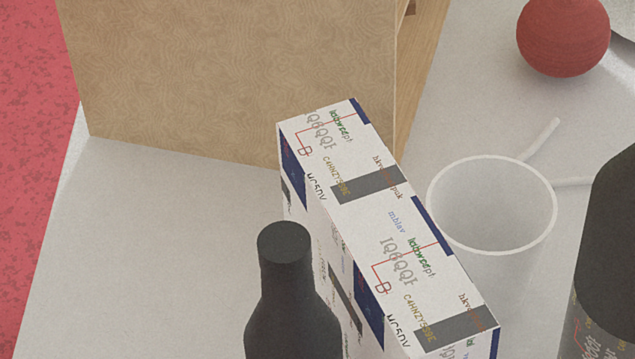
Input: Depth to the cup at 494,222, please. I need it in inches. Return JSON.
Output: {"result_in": 36}
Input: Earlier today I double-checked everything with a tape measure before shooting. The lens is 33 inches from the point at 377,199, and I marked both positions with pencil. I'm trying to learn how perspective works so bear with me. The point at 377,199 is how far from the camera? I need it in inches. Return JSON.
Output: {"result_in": 33}
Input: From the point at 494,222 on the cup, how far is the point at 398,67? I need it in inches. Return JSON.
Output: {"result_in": 9}
